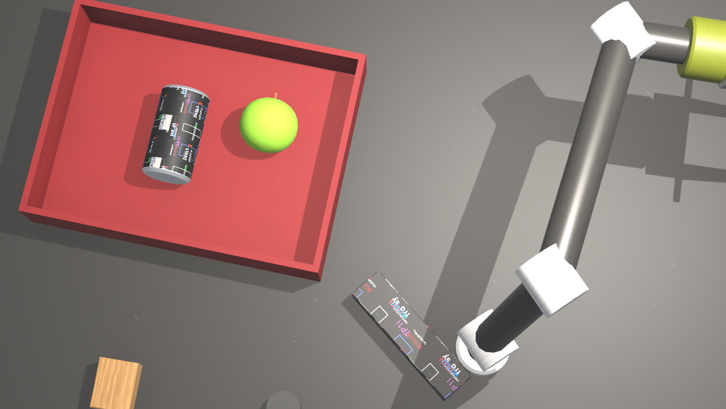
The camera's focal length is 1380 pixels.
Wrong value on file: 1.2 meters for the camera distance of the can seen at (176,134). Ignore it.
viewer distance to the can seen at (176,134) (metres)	1.83
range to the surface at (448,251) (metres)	1.86
